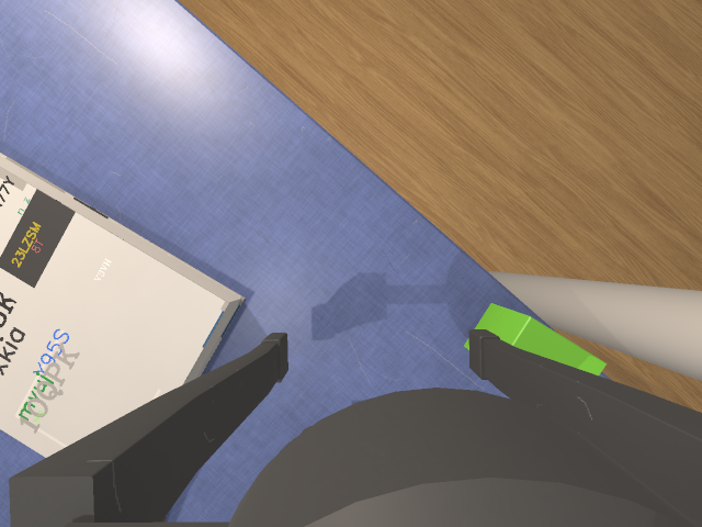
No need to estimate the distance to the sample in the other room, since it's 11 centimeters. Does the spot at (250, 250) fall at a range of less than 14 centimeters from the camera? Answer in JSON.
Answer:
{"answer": false}
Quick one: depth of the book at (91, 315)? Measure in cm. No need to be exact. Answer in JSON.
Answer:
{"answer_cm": 18}
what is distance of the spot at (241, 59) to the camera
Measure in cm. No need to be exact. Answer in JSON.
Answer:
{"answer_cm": 20}
